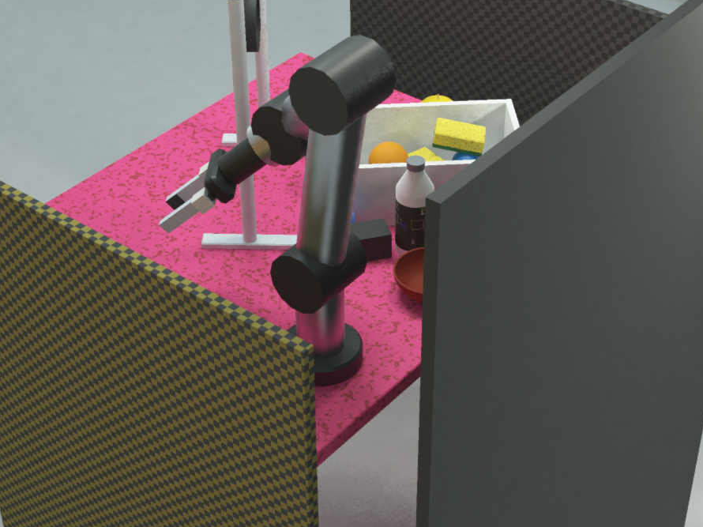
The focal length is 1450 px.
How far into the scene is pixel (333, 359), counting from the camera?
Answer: 7 feet
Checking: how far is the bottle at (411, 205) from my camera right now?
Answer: 7.7 feet
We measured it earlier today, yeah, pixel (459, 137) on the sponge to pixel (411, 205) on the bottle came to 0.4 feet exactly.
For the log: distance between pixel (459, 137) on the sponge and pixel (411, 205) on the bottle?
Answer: 0.4 feet
